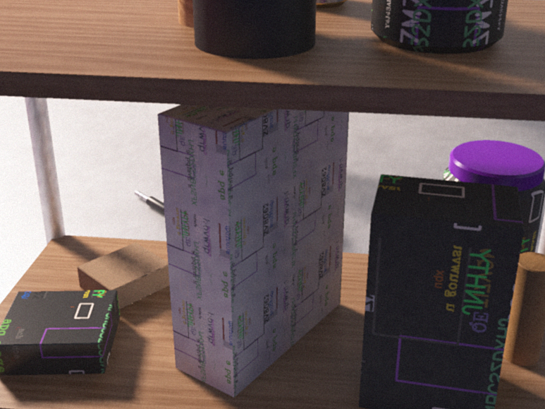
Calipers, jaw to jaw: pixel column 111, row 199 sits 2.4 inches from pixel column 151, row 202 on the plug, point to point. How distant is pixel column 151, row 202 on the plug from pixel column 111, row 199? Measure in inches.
2.4 inches
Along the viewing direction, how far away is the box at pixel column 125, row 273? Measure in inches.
approx. 27 inches
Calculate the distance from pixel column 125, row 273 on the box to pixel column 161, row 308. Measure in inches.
approx. 1.8 inches
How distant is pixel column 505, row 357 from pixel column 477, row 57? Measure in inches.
approx. 10.4 inches
